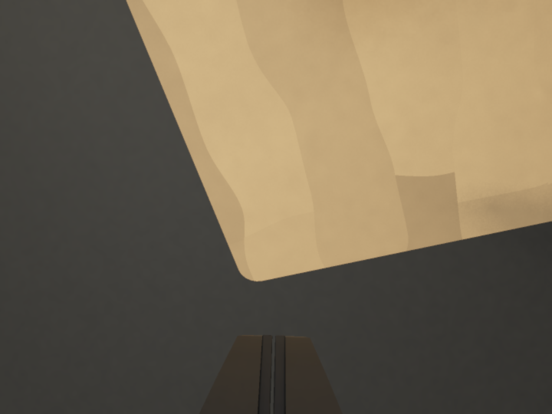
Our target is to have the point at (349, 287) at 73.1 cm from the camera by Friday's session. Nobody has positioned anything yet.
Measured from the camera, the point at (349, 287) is 27.5 cm away.
